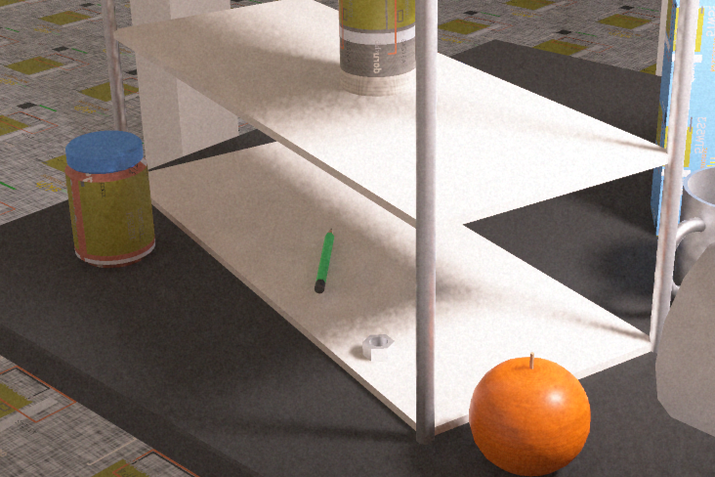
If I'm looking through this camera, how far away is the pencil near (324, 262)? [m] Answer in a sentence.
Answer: The distance from the camera to the pencil near (324, 262) is 0.959 m.
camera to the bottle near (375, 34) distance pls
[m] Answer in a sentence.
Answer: The bottle near (375, 34) sits 0.885 m from the camera.
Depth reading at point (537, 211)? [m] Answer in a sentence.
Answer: Point (537, 211) sits 1.068 m from the camera.
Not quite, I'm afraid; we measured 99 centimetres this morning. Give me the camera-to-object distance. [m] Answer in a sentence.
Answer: The distance from the camera to point (537, 211) is 0.99 m.
